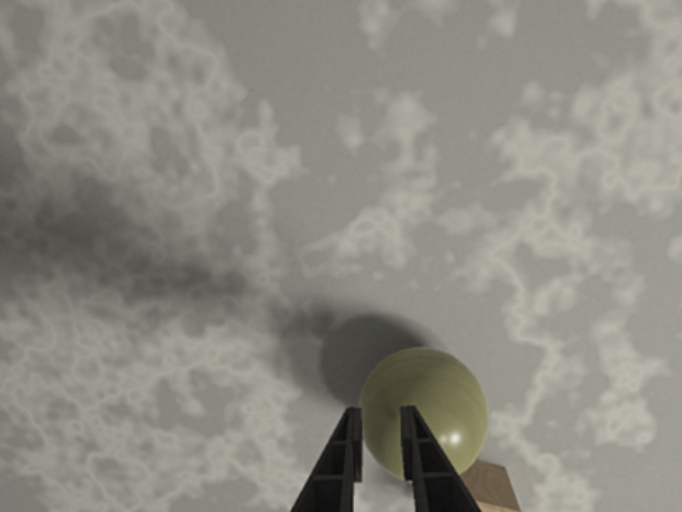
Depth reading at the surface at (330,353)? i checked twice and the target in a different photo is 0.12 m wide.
0.207 m
